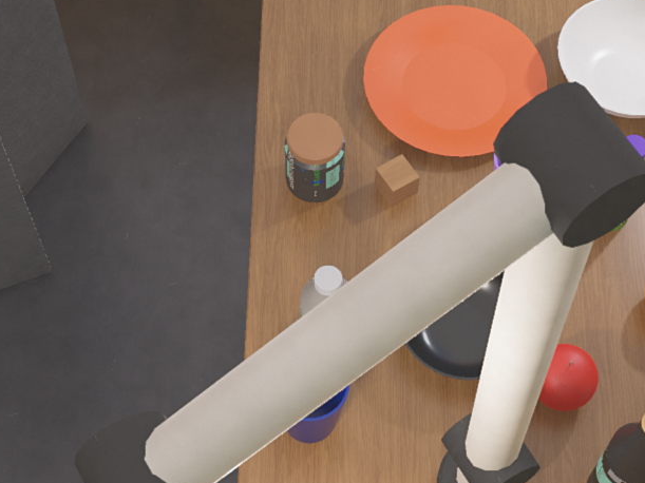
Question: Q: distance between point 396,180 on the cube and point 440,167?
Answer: Roughly 8.4 centimetres in a straight line.

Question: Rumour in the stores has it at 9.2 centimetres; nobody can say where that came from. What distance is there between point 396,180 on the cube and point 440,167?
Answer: I get 8.4 centimetres.

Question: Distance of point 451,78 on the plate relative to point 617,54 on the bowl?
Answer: I'd say 22.7 centimetres.

